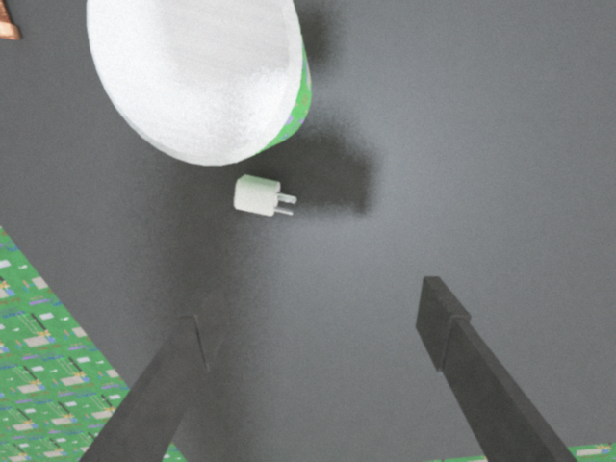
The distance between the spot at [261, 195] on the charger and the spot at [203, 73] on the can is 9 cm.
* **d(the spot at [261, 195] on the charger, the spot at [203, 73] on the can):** 9 cm.
